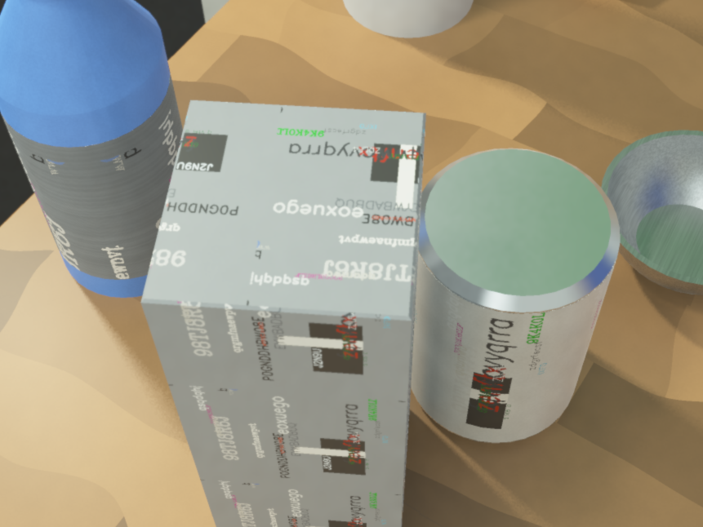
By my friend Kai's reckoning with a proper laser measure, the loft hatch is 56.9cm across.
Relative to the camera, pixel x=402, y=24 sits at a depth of 58.1cm.
